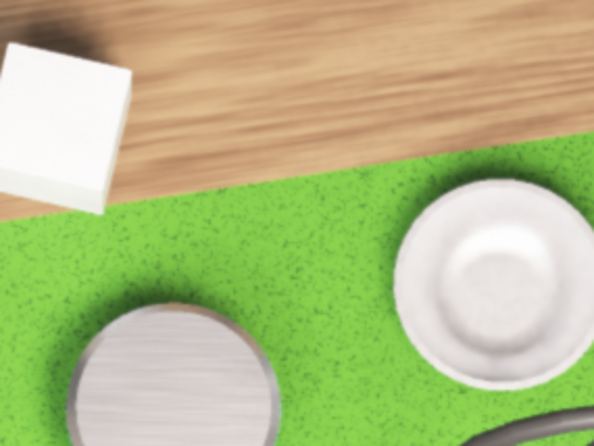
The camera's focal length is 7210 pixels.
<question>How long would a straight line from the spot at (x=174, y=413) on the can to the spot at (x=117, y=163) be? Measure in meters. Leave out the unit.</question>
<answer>0.12</answer>
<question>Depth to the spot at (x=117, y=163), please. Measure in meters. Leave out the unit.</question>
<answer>2.9</answer>
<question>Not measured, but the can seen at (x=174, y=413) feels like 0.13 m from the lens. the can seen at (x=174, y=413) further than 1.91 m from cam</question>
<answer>Yes.</answer>
